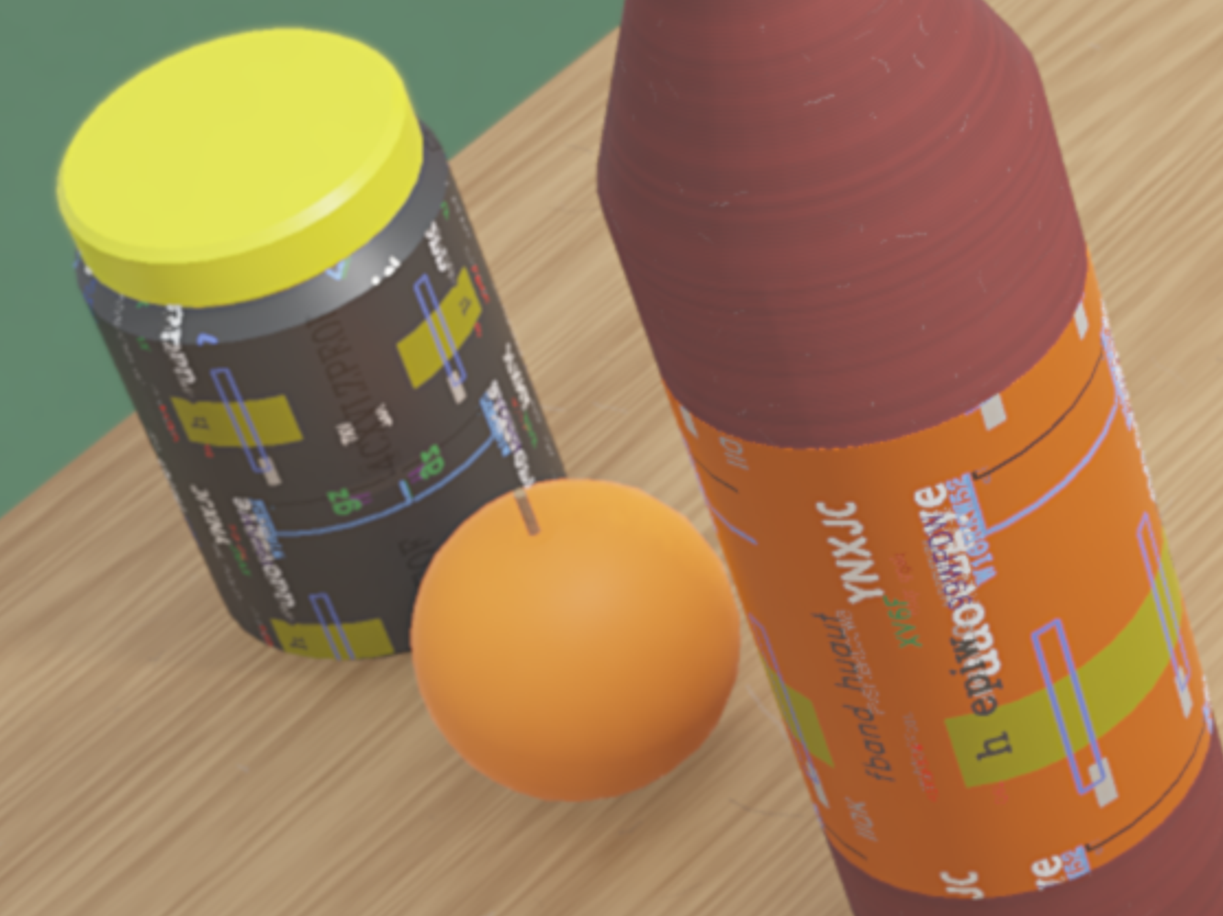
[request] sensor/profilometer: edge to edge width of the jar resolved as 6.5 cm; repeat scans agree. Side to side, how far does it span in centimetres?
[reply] 6.5
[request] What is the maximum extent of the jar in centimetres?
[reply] 9.9
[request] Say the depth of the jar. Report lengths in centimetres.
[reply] 85.2
